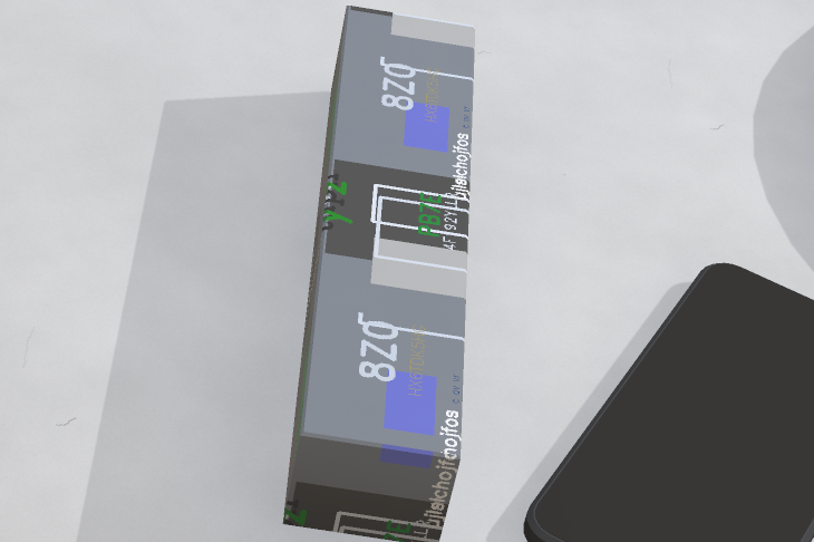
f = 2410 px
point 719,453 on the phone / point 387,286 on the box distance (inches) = 4.2
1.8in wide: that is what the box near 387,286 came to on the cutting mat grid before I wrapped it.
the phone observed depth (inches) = 28
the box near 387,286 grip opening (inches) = 1.8
